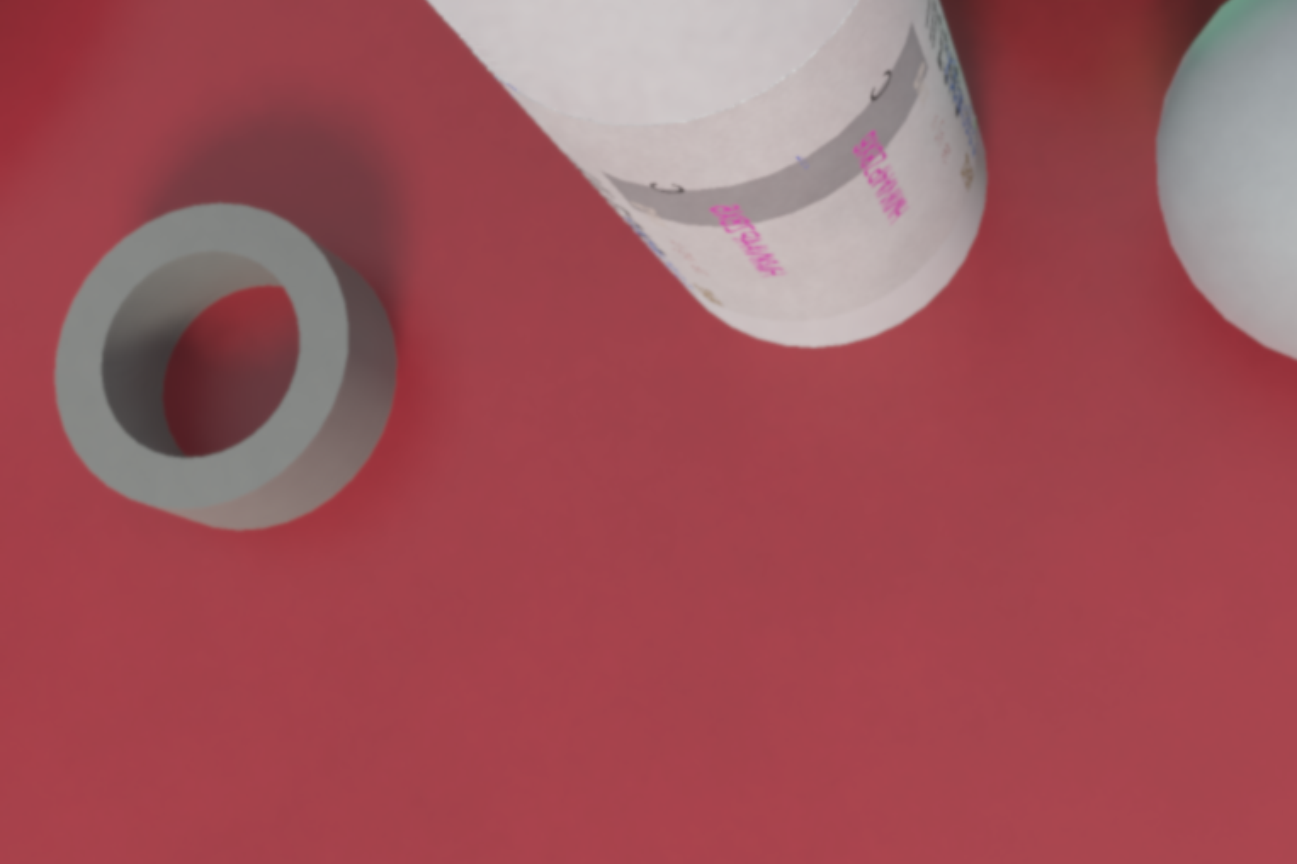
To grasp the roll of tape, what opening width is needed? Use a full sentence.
In reality, the roll of tape is 50 mm wide.
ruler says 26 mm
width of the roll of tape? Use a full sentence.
In reality, the roll of tape is 26 mm wide.
